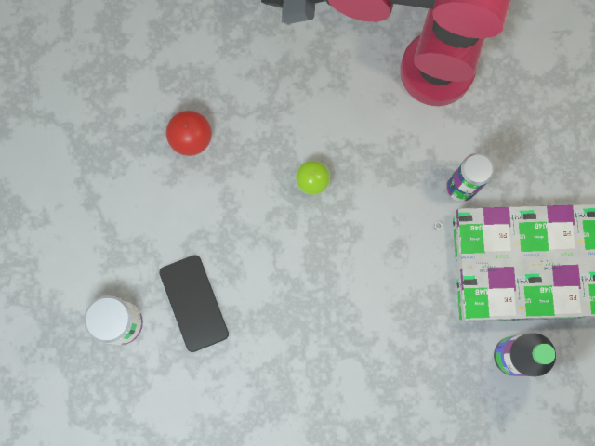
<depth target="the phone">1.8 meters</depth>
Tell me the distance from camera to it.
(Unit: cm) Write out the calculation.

Distance = 180.0 cm (your figure)
So the depth is 180.0 cm.
